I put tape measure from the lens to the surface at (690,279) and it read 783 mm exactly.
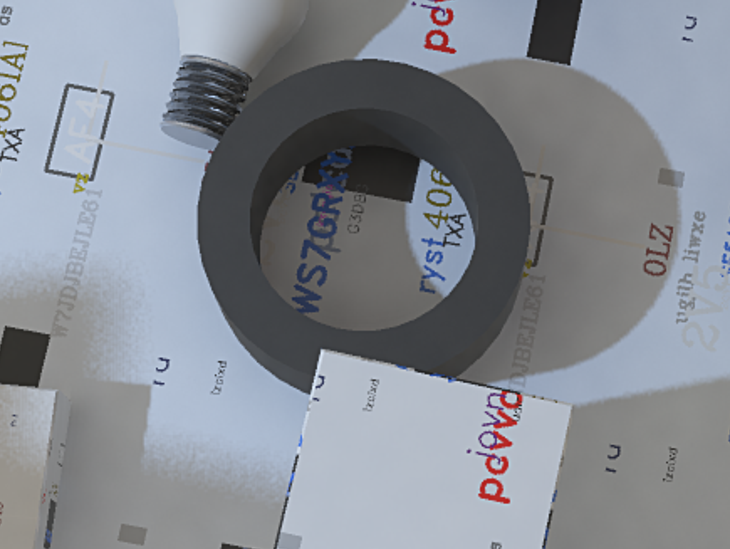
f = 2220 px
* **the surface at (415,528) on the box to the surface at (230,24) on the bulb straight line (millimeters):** 253
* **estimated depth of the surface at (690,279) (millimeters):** 783
